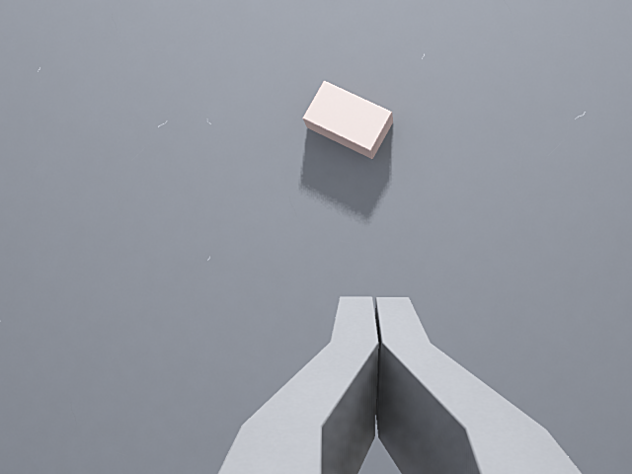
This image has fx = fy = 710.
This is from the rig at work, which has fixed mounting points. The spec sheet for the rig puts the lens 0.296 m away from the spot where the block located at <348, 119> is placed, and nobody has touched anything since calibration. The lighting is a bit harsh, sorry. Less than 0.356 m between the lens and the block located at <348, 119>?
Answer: yes
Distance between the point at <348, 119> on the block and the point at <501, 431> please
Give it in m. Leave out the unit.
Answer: 0.227
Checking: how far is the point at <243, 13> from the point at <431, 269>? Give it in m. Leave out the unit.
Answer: 0.146
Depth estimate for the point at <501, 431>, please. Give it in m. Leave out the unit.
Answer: 0.081
